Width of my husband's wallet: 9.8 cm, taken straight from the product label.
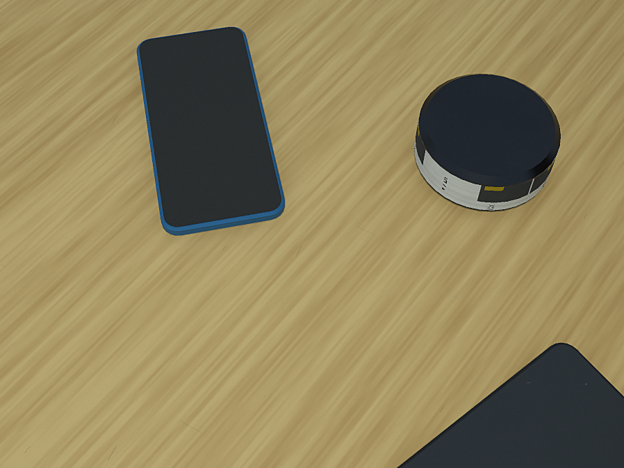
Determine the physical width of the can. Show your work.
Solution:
Distance ≈ 58.5 cm
Opposite edges: (418, 119), (552, 164)
Apparent size = sqrt((552 - 418)^2 + (164 - 119)^2) = 141 px
Focal length ≈ 980 px
Actual size = distance * apparent size / focal length = 58.5 * 141 / 980 = 8.4 cm
